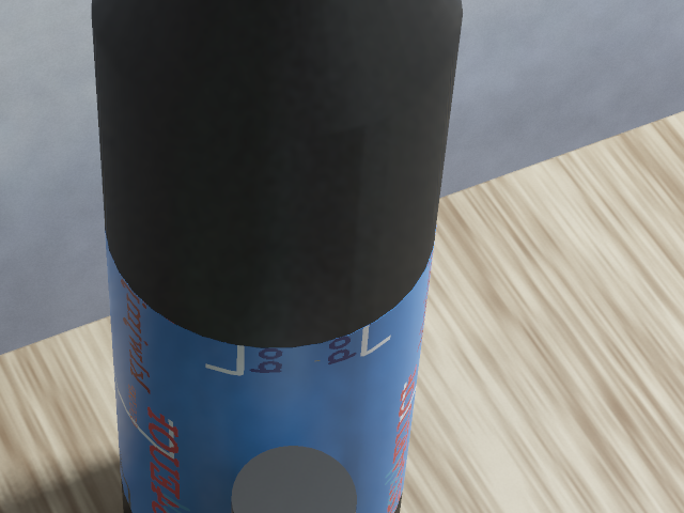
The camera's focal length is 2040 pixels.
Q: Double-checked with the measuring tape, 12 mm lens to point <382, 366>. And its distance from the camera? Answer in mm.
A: I think there's been a mix-up: it looks like 540 mm, not 12 mm.
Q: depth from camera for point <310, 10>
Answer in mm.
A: around 444 mm
